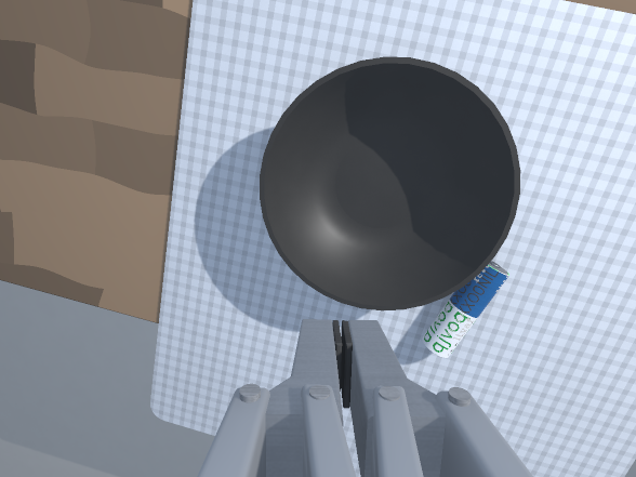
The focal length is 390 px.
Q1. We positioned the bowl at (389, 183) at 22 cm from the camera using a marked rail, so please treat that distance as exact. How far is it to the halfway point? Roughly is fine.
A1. That would be 11 cm.

